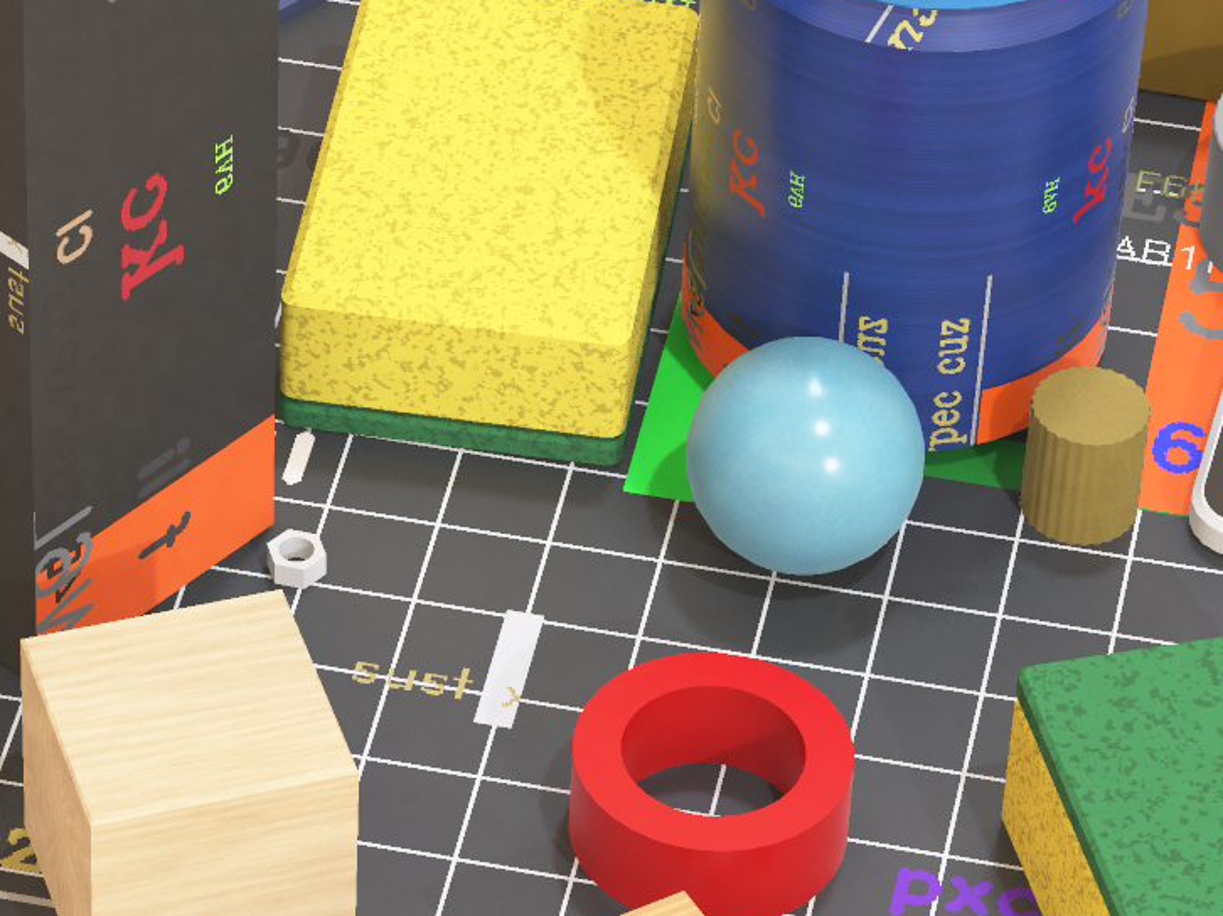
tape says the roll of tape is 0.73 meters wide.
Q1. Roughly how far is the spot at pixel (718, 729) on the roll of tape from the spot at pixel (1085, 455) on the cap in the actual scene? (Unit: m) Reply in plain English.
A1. About 0.09 meters apart.

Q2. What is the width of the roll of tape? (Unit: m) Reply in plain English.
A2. That 0.73 meters doesn't fit this picture. I'd estimate 0.048 meters.

